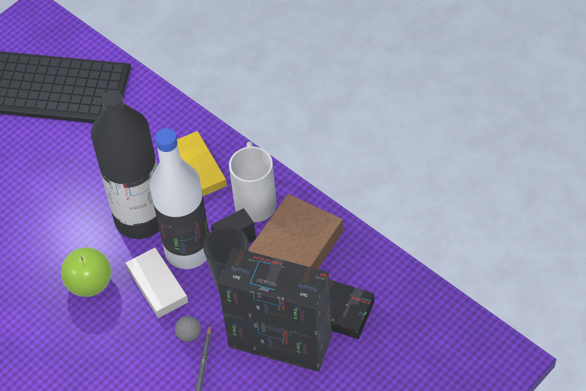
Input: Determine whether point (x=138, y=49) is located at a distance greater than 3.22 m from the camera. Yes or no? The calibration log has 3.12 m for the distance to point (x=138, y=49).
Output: no
